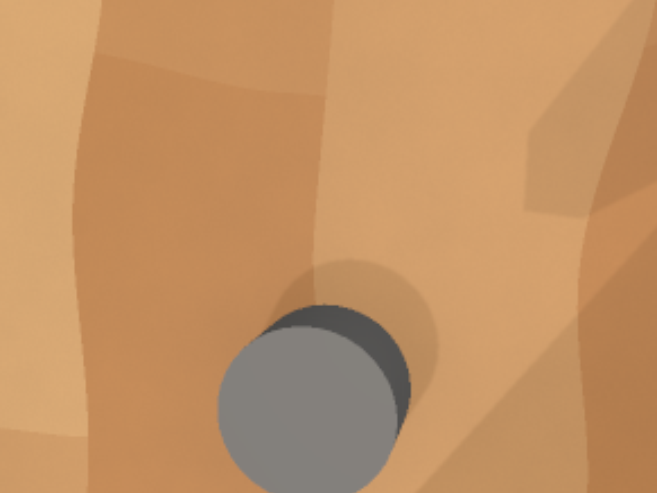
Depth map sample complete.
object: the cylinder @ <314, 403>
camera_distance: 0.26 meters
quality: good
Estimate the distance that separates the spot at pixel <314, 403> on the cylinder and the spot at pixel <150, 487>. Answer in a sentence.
I get 0.08 meters.
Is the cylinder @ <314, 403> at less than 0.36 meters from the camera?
Yes.
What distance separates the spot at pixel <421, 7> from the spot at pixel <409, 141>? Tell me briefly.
Straight line: 0.035 meters.
